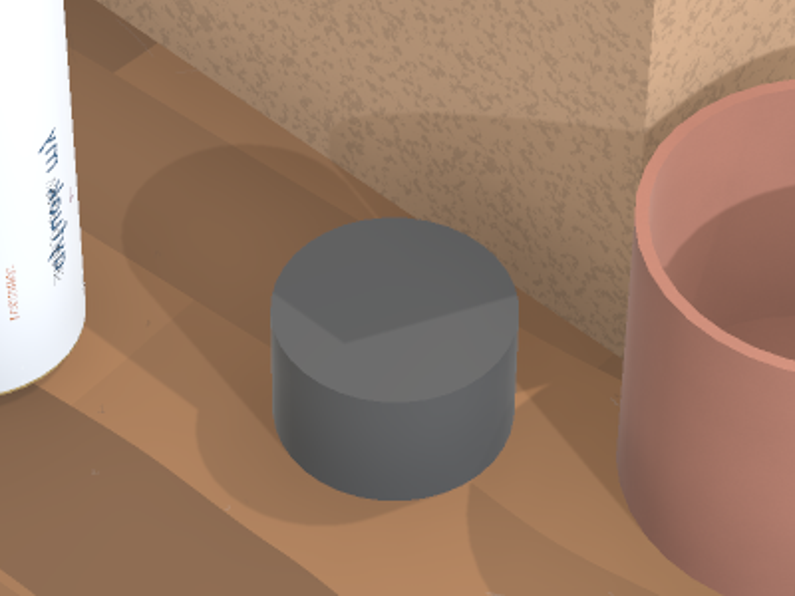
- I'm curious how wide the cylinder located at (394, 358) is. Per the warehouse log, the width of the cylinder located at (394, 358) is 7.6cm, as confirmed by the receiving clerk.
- 7.6cm
